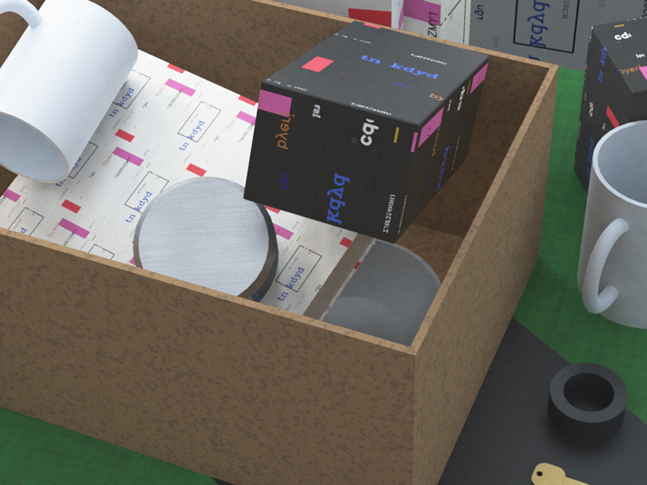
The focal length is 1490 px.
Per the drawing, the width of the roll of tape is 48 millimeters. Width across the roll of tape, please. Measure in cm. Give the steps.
True span ≈ 4.8 cm (given)
So the width is 4.8 cm.
